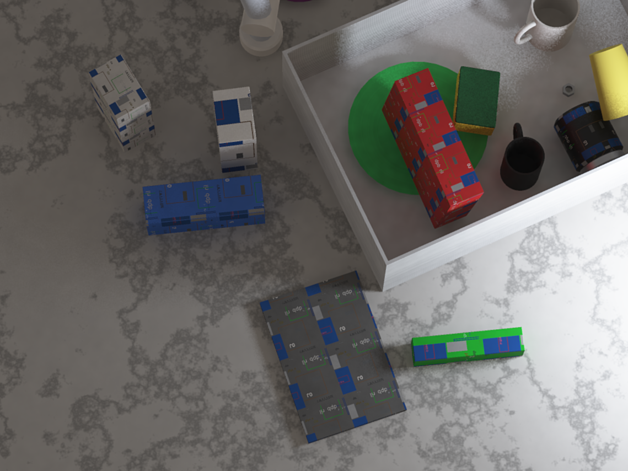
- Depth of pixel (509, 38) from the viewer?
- 3.94 meters
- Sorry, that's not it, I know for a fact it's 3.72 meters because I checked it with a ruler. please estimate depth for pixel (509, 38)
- 3.72 meters
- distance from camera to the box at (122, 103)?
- 3.51 meters
